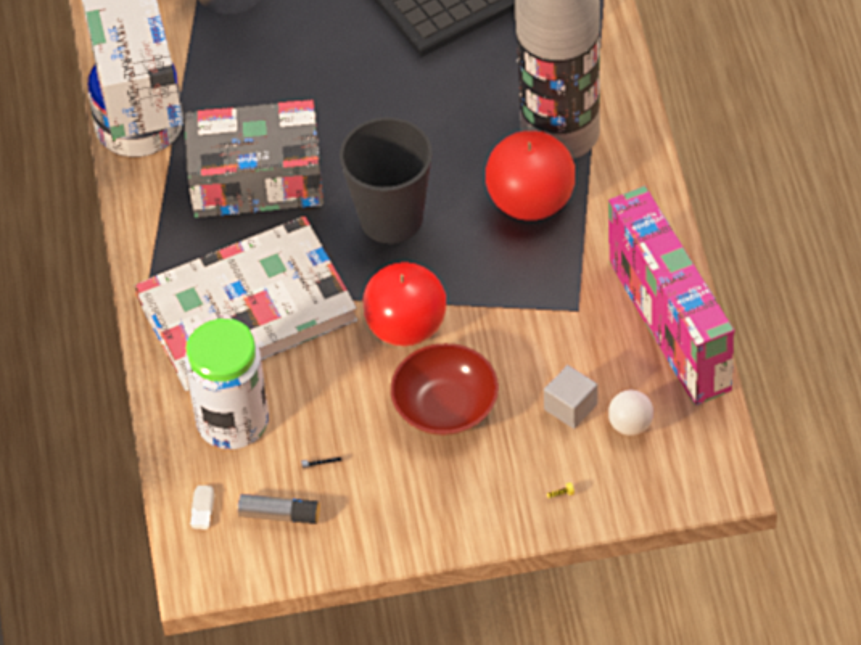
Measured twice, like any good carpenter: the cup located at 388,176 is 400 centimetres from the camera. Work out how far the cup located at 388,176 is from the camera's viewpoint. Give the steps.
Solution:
Distance from the camera ~ 400.0 cm (your figure)
There's nothing to calculate: the depth is 400.0 cm.
